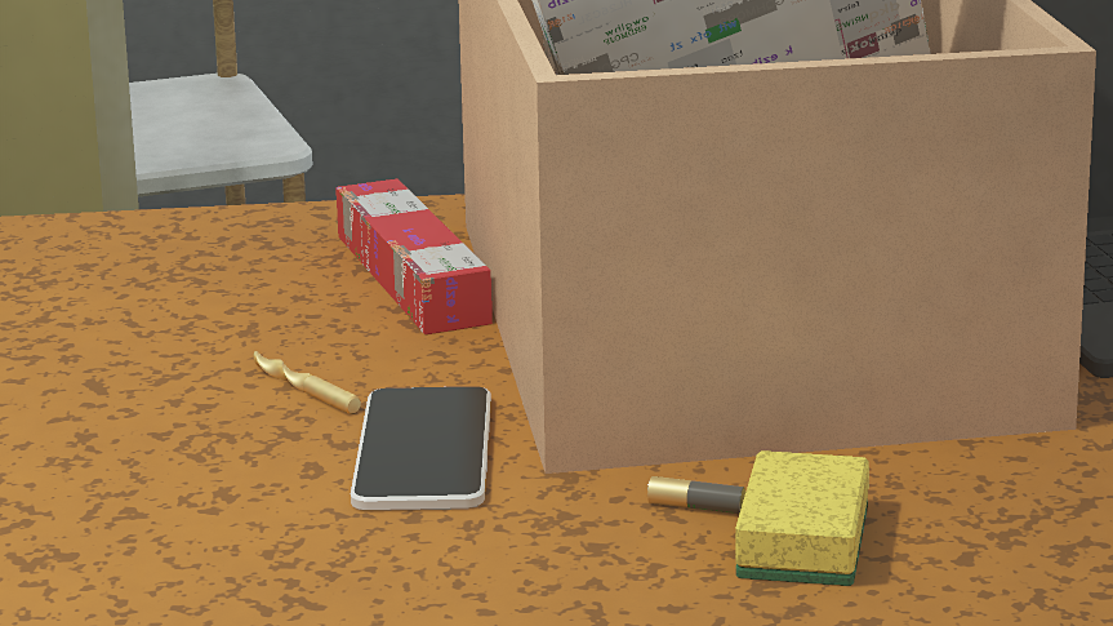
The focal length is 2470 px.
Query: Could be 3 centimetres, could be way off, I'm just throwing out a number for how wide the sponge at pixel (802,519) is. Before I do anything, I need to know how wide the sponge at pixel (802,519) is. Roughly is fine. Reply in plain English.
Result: 6 centimetres wide.
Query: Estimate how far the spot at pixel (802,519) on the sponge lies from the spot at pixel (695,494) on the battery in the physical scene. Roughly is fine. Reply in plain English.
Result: About 9 centimetres, straight-line.
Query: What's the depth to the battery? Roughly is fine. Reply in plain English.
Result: It's about 128 centimetres away.
